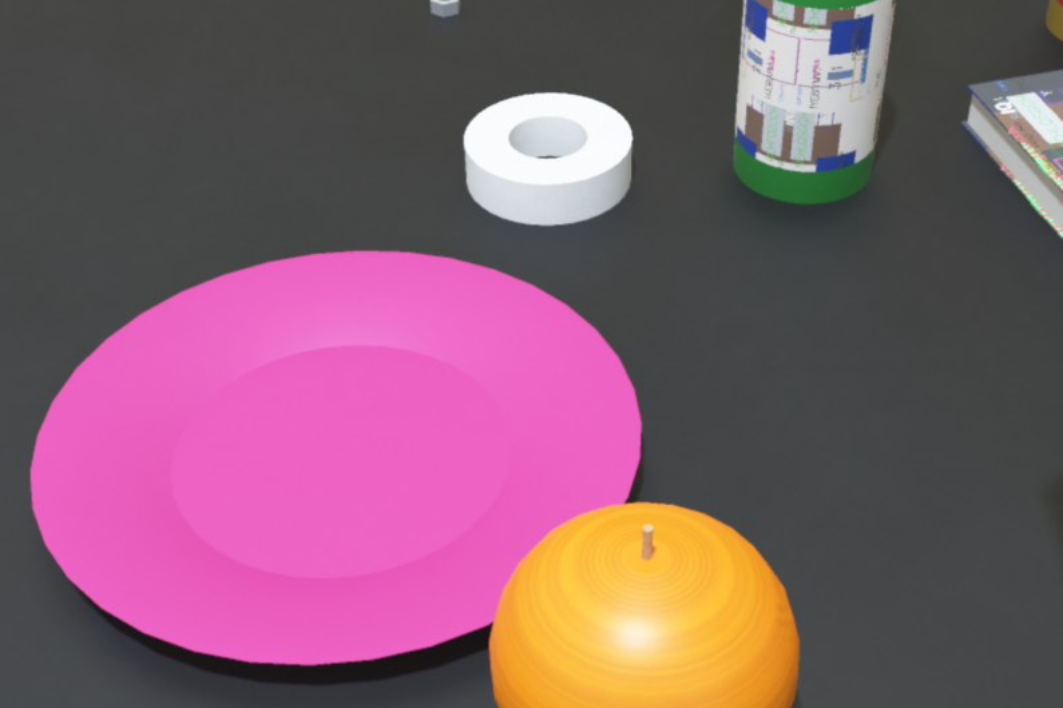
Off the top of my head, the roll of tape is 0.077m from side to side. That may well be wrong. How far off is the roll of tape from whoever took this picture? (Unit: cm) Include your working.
Real span ≈ 6.4 cm
Endpoints: (465, 158), (630, 158)
Apparent span = 630 − 465 = 165 px
Focal length ≈ 1640 px
Depth = focal length × real span / apparent span = 1640 × 6.4 / 165 = 63.6 cm
